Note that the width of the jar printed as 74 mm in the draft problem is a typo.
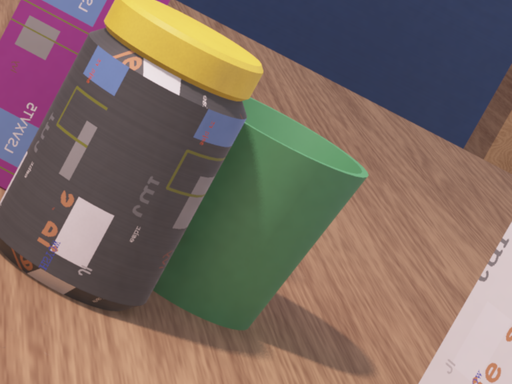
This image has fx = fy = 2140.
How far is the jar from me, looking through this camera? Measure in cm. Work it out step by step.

Real span ≈ 6.6 cm
Endpoints: (47, 113), (203, 196)
Span in the image = √((203 − 47)² + (196 − 113)²) = 177 px
Depth = focal length × real span / span in the image = 2140 × 6.6 / 177 = 79.8 cm
